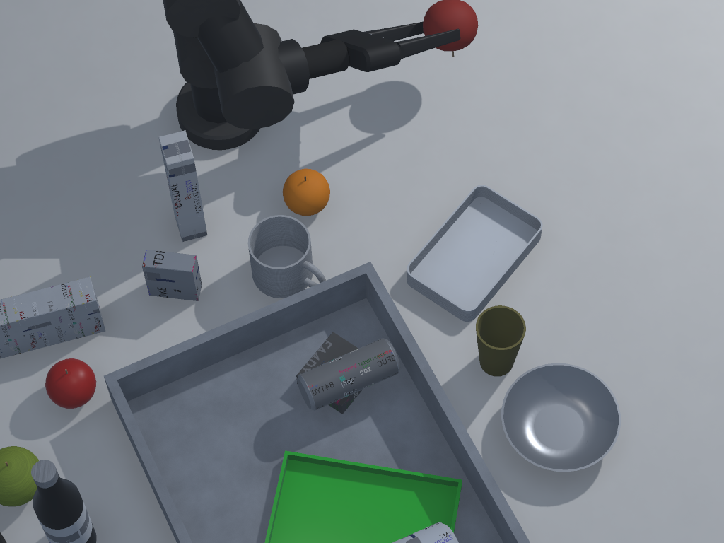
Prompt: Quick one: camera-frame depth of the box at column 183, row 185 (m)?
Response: 2.36

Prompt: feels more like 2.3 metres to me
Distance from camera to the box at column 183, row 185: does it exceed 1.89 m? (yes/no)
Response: Yes

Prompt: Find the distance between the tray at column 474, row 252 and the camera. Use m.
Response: 2.47

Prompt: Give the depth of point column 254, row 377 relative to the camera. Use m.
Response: 2.37

